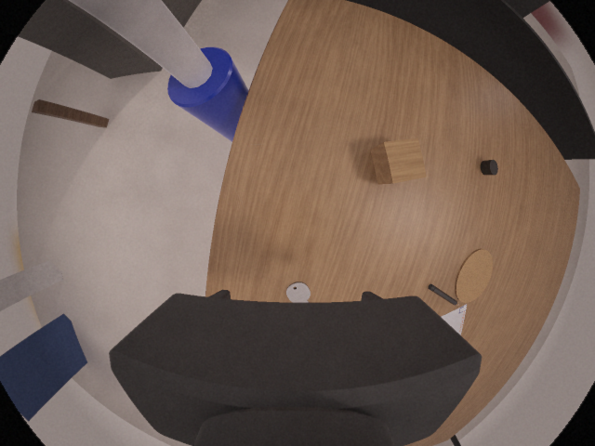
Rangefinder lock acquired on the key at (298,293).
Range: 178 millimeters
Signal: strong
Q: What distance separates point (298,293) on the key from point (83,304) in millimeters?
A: 1765 millimeters.
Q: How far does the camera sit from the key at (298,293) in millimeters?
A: 178 millimeters.
